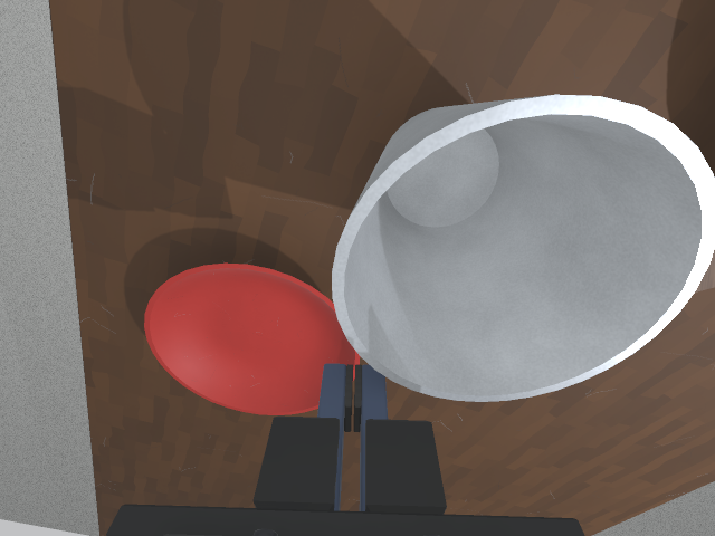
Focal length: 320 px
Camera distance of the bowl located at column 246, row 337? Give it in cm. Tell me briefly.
Roughly 21.7 centimeters from the viewpoint.
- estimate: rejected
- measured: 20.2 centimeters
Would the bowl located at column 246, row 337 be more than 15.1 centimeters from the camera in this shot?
Yes.
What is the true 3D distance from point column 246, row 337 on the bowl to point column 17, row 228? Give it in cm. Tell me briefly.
151.4 centimeters
